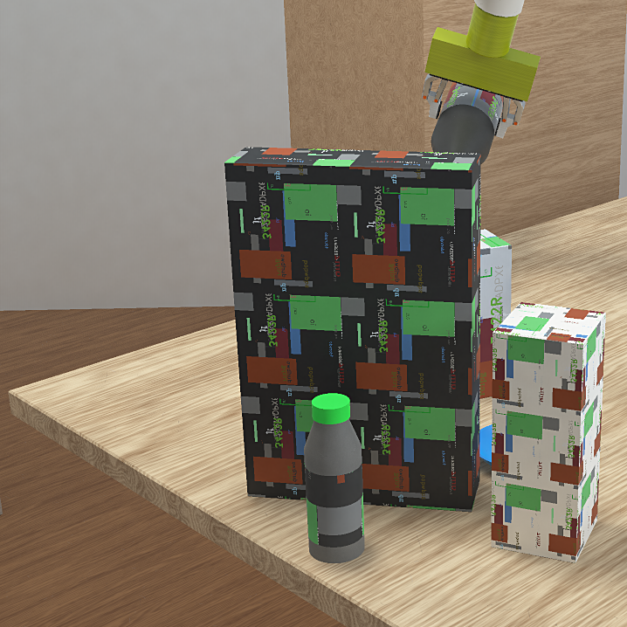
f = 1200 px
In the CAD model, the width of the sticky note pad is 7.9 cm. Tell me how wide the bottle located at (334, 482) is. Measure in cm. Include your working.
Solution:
Distance ~ 95.8 cm
Endpoints: (306, 479), (362, 477)
Size in the image = sqrt((362 - 306)**2 + (479 - 477)**2) = 56 px
Physical size = distance * size in the image / focal length = 95.8 * 56 / 1200 = 4.5 cm
